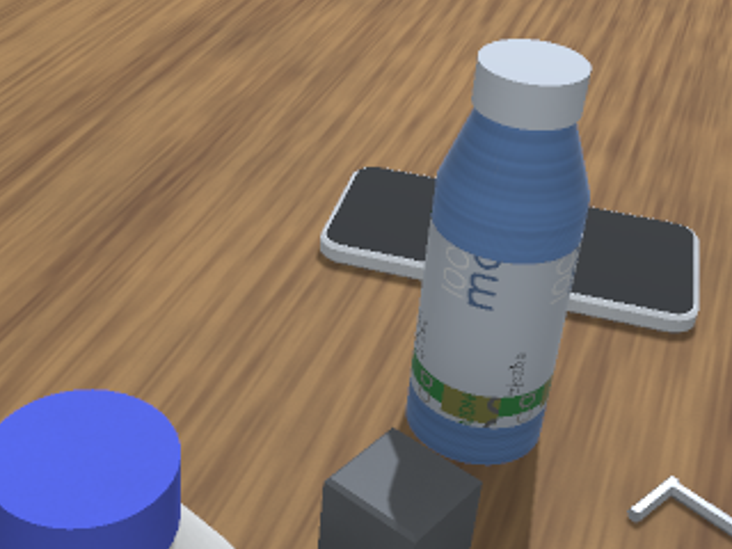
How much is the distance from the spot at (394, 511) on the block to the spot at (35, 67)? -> 35.9 centimeters.
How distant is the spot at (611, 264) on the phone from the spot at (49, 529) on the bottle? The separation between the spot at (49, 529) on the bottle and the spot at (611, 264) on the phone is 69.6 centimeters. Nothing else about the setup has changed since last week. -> 69.6 centimeters.
